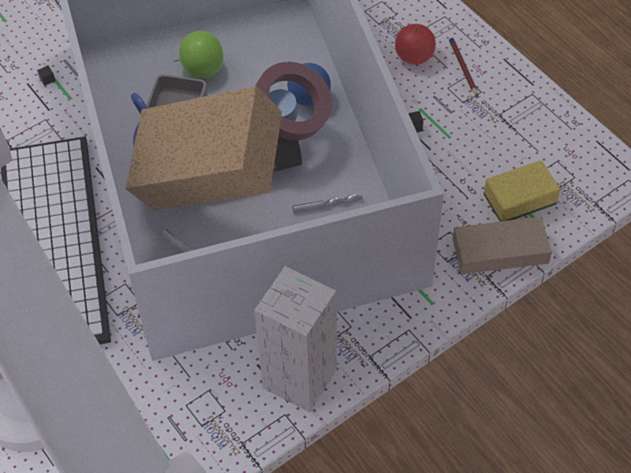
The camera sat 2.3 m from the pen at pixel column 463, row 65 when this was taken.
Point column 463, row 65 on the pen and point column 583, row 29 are 1.5 m apart.
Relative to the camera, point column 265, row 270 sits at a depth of 1.85 m.
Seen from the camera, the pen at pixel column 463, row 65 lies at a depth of 2.3 m.
